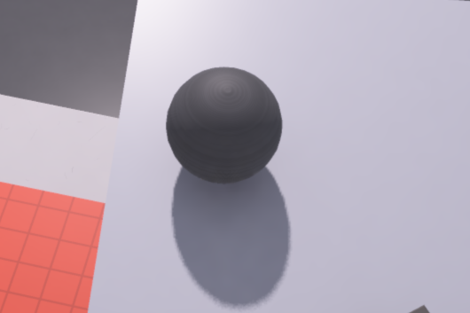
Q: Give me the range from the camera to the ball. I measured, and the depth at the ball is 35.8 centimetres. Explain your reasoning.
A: Distance from the camera ≈ 35.8 cm (as stated)
There's nothing to calculate: the depth is 35.8 cm.
